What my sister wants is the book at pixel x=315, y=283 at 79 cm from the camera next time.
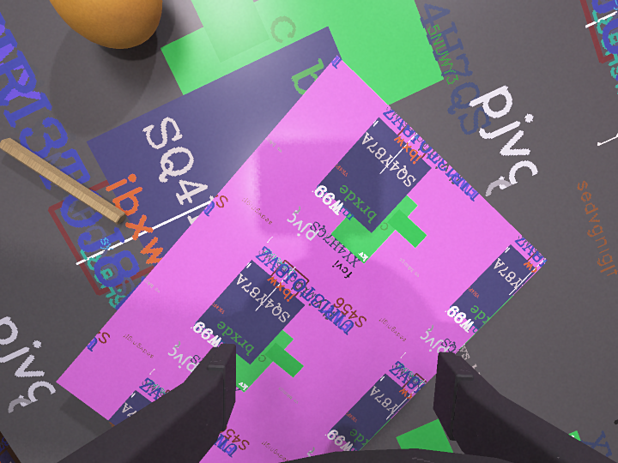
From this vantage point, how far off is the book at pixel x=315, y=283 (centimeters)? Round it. 15 cm.
